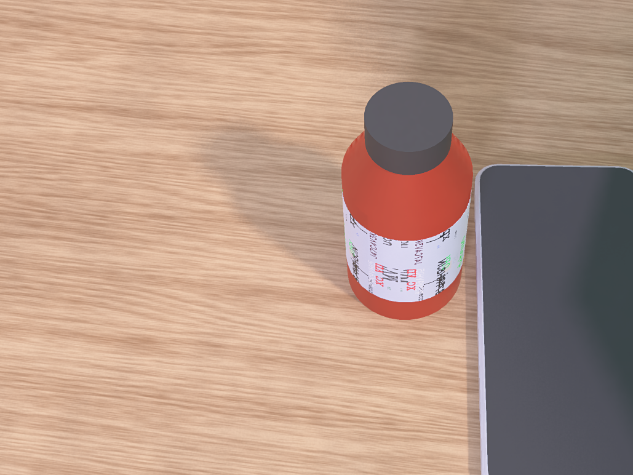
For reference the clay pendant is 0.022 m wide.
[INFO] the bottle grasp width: 0.046 m
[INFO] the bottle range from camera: 0.37 m
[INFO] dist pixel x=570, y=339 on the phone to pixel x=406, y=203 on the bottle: 0.097 m
